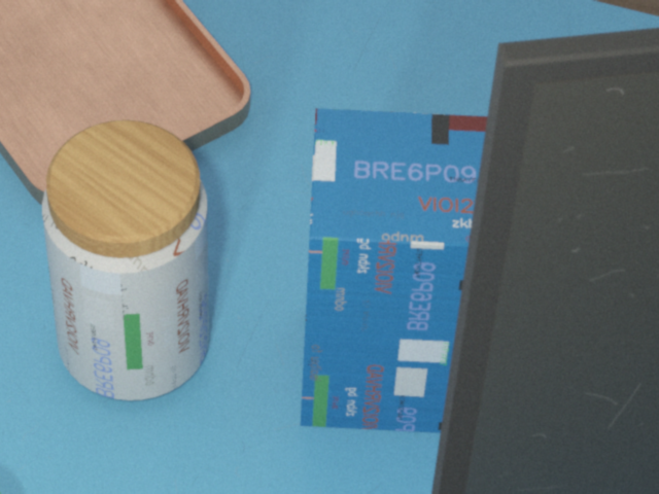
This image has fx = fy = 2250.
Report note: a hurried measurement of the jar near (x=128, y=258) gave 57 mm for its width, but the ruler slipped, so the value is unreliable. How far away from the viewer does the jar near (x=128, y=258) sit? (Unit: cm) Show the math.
True size ~ 7.0 cm
Opposite edges: (48, 263), (207, 257)
Size in pixels = sqrt((207 - 48)**2 + (263 - 257)**2) = 159 px
Distance from the camera = focal length * true size / size in pixels = 2250 * 7.0 / 159 = 99.1 cm
